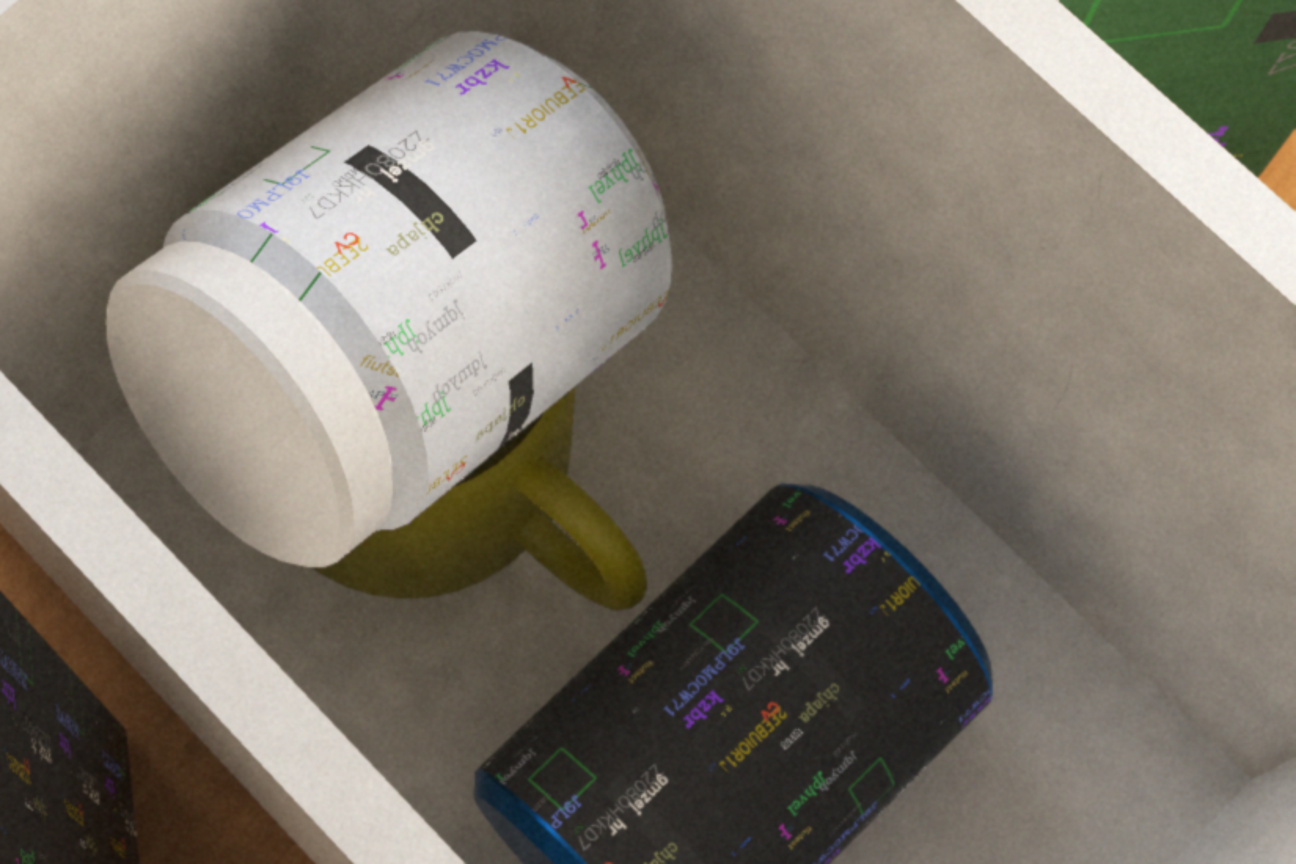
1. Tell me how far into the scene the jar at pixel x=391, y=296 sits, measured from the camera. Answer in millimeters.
479 millimeters
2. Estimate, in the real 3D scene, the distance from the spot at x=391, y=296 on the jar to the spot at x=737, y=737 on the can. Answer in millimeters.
145 millimeters
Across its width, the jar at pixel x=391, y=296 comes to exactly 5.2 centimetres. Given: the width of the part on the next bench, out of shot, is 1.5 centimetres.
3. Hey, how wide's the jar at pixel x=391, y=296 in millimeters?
52 millimeters
